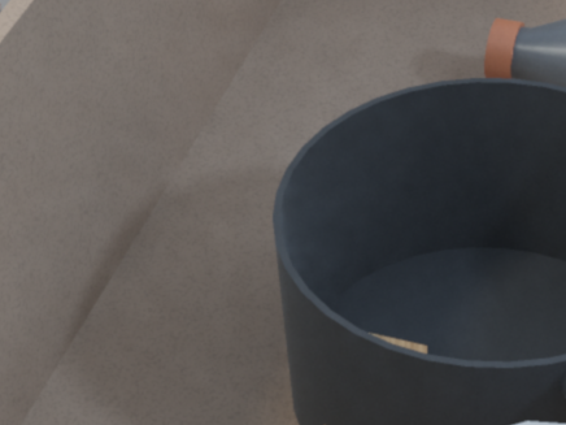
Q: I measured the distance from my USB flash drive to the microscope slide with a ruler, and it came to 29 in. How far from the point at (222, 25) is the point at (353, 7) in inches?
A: A straight line from the point at (353, 7) to the point at (222, 25) would be 4 in long.
